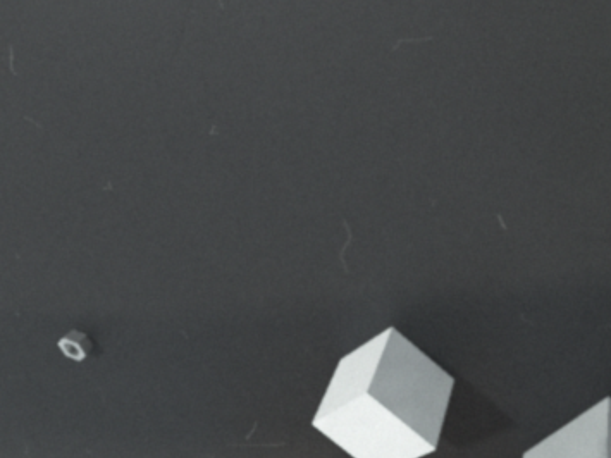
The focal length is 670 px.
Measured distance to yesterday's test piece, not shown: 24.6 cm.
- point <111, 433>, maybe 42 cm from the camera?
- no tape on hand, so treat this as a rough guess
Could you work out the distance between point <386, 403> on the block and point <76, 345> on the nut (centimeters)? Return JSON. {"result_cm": 16.6}
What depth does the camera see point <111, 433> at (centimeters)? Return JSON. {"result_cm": 38.1}
